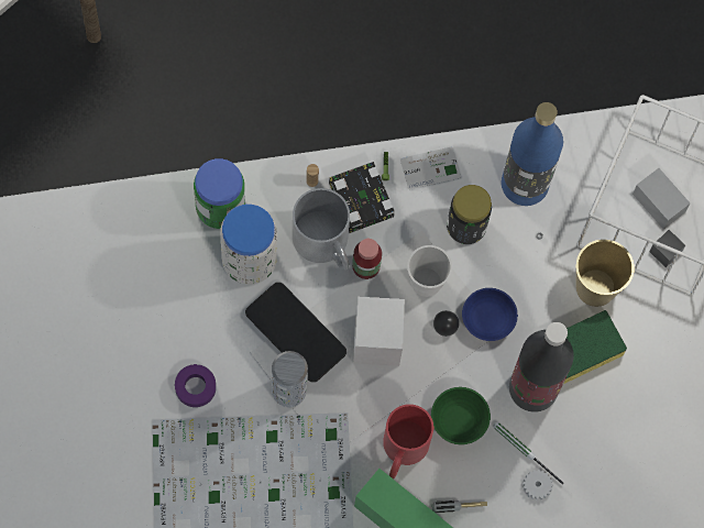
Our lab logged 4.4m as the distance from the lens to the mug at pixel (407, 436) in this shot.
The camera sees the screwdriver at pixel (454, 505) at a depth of 4.35m.
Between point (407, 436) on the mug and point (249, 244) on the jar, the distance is 0.48m.
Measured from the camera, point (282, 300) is 4.47m away.
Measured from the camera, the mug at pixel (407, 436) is 4.4m away.
